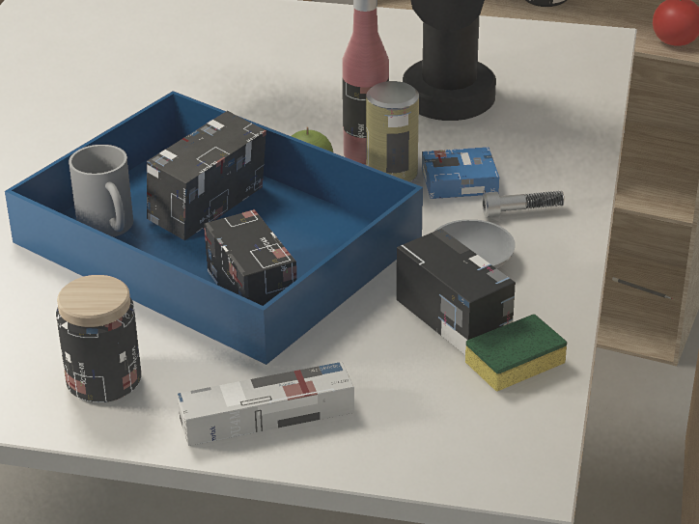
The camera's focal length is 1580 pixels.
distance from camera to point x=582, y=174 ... 6.7 feet
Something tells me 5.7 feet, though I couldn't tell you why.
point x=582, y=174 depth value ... 6.7 feet
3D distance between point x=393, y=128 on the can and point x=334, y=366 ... 1.3 feet
